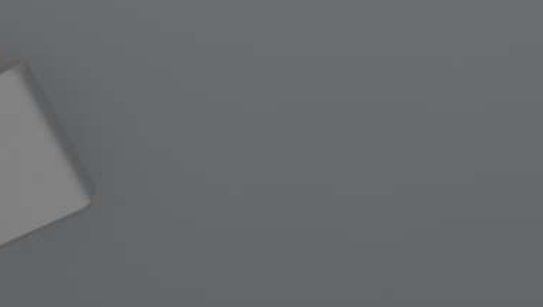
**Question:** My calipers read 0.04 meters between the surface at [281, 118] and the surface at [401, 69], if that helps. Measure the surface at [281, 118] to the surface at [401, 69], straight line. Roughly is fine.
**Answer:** 0.04 meters

